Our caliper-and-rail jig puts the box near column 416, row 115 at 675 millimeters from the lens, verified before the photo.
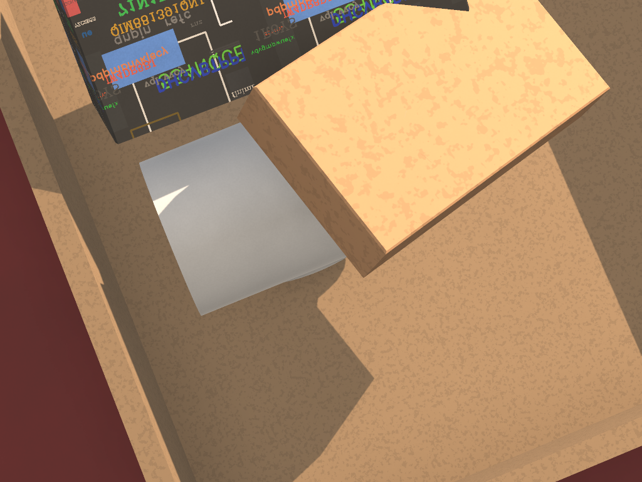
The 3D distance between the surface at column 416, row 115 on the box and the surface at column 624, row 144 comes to 187 millimeters.
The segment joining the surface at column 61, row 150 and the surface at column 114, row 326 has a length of 135 millimeters.
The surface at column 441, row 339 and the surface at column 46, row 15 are 266 millimeters apart.
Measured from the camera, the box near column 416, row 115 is 675 millimeters away.
